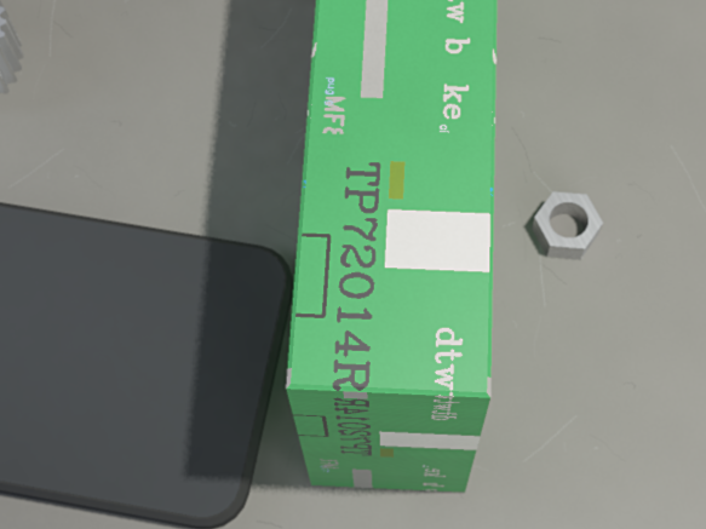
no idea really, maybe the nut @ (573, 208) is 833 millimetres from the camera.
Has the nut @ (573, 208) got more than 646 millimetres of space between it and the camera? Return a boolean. False
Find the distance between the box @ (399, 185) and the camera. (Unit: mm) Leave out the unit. 268
